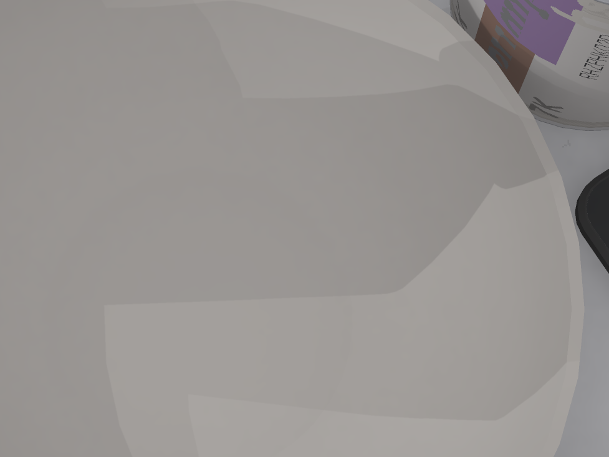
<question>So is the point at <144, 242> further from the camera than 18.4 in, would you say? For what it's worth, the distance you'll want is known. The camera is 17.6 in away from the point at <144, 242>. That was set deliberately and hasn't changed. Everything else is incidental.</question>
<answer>no</answer>
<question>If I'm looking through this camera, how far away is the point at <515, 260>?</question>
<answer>16.8 in</answer>
